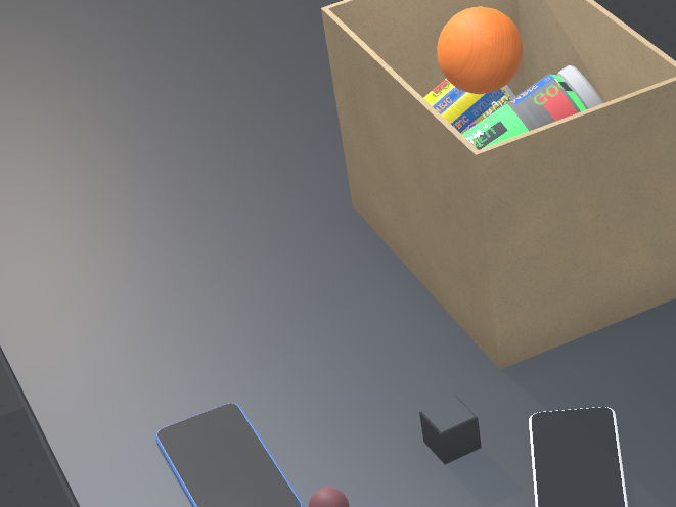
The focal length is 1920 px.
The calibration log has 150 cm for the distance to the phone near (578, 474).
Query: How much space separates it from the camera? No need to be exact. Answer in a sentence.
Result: No need to estimate: it's 150 cm.
